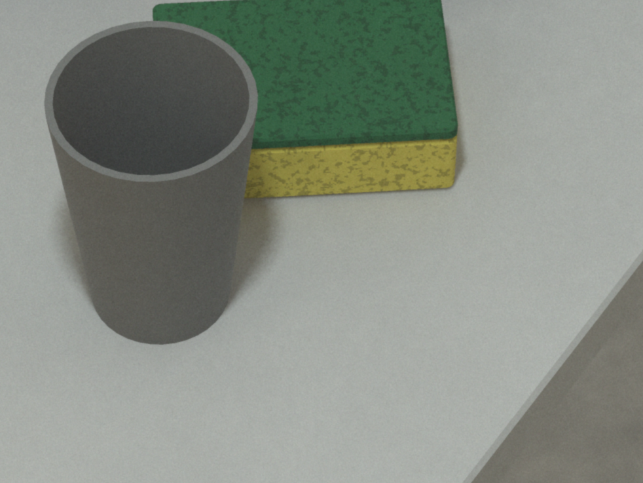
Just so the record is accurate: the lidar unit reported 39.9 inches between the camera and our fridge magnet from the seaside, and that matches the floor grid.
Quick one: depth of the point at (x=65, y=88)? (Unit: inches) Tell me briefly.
45.9 inches from the camera.
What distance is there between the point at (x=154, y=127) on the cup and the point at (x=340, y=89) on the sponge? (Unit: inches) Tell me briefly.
Approximately 3.3 inches.
